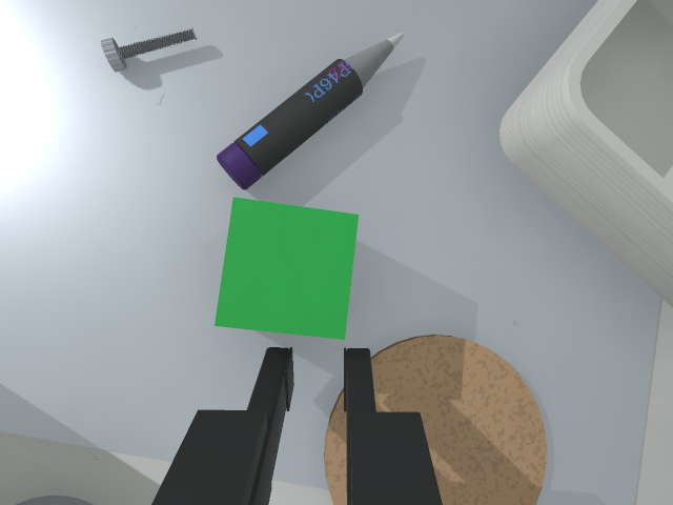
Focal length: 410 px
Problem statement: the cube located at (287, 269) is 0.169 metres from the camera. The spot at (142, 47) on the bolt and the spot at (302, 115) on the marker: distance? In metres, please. 0.09
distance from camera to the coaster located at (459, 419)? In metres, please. 0.22
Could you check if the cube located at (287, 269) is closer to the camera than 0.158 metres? No.
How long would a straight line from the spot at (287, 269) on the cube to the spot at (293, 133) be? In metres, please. 0.077
